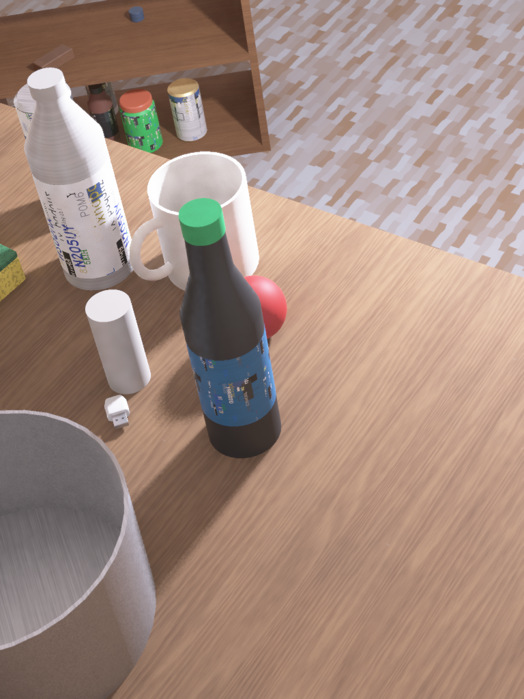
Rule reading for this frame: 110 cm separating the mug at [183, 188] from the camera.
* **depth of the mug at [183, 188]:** 110 cm.
